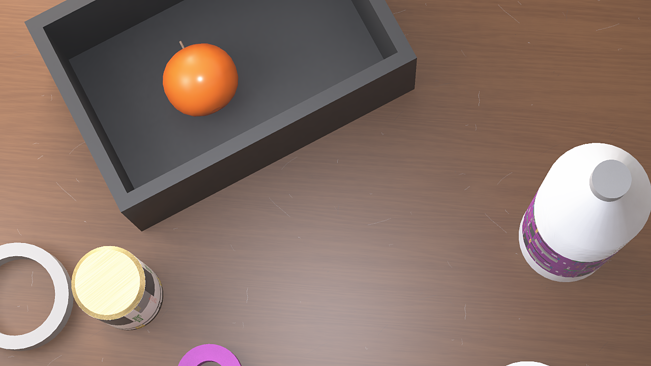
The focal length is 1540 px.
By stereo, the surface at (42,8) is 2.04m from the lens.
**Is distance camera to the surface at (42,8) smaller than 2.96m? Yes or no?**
Yes

